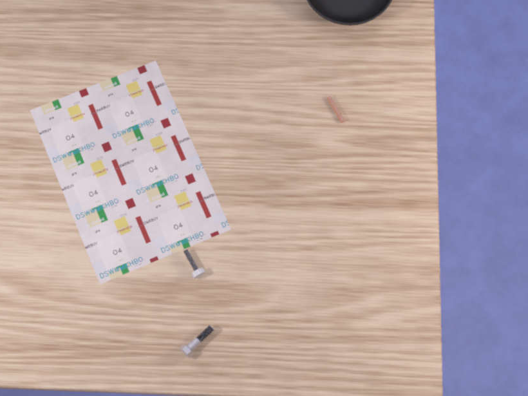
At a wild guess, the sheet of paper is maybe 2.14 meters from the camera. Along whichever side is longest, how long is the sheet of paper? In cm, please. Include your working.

Distance ≈ 154.7 cm
Edges: (94, 85), (165, 256)
Size in the image = √((165 - 94)² + (256 - 85)²) = 185 px
Focal length ≈ 1020 px
Real size = distance × size in the image / focal length = 154.7 × 185 / 1020 = 28.1 cm
